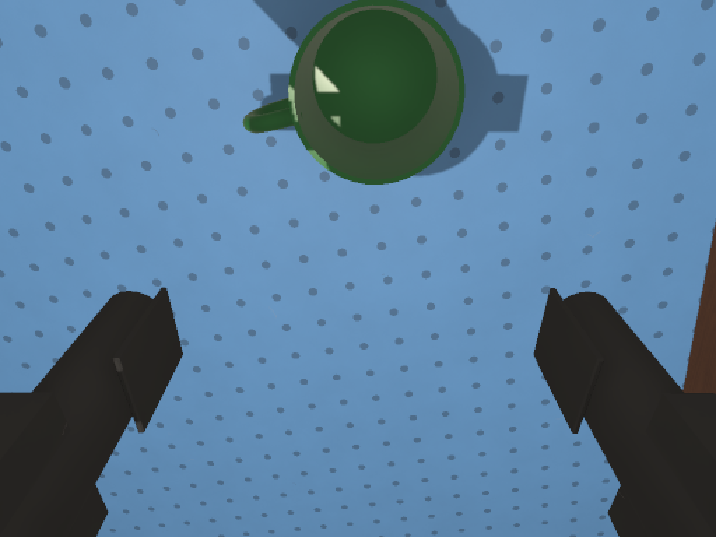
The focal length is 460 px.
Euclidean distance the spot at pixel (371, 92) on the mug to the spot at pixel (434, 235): 4.7 inches
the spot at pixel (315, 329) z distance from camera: 16.3 inches
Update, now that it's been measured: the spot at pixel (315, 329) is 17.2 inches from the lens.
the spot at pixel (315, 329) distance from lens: 17.2 inches
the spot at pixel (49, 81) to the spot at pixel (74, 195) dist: 3.4 inches
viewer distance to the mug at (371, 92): 13 inches
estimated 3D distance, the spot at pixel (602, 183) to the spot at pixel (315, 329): 10.9 inches
